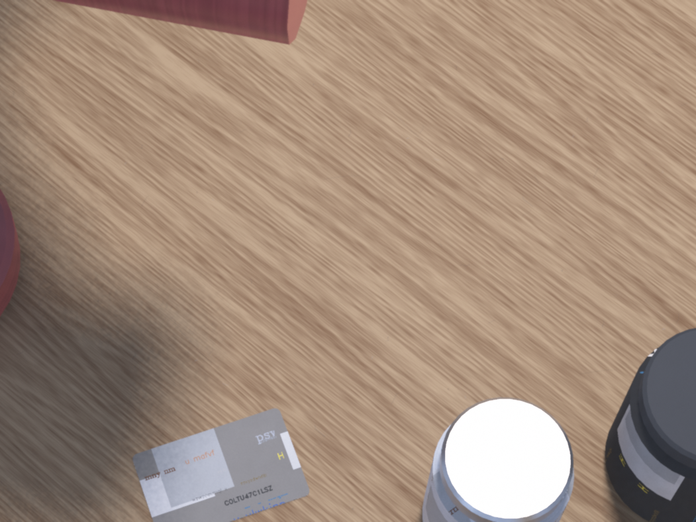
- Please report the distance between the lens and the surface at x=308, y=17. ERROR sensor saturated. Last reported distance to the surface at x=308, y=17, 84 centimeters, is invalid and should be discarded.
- The distance from the camera to the surface at x=308, y=17 is 116.6 centimeters.
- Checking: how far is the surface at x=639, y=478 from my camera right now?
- The depth of the surface at x=639, y=478 is 99.4 centimeters.
